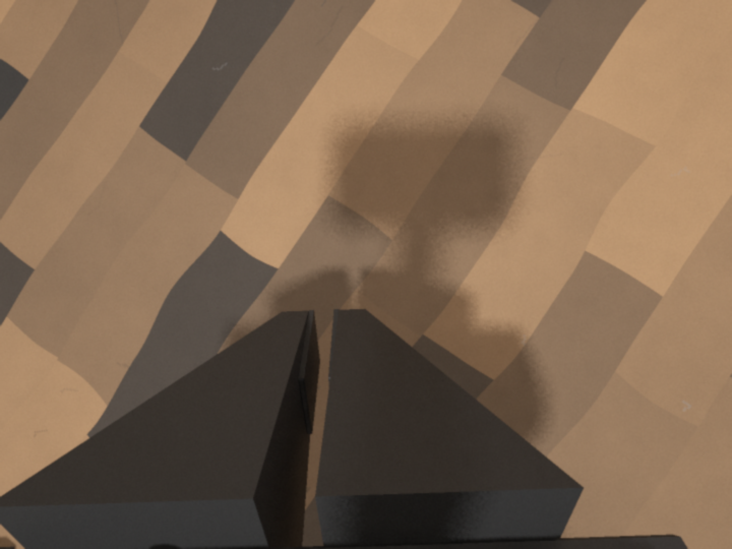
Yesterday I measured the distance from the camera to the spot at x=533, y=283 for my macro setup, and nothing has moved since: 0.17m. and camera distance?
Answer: 0.17m
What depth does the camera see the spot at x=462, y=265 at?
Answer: 0.175m
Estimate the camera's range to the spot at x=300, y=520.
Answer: 0.089m
